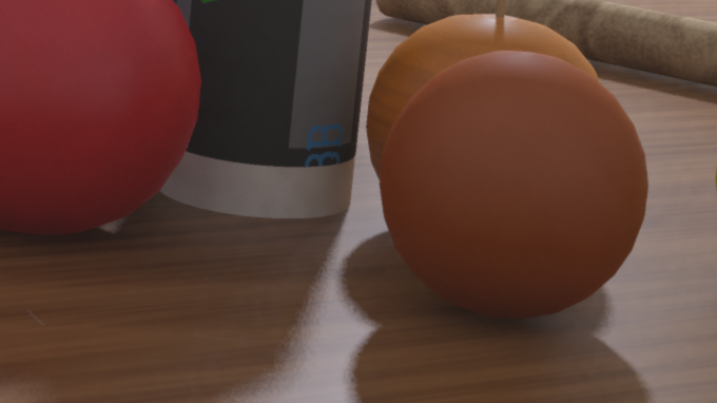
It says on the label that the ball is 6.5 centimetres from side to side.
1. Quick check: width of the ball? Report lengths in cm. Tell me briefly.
6.5 centimetres wide.
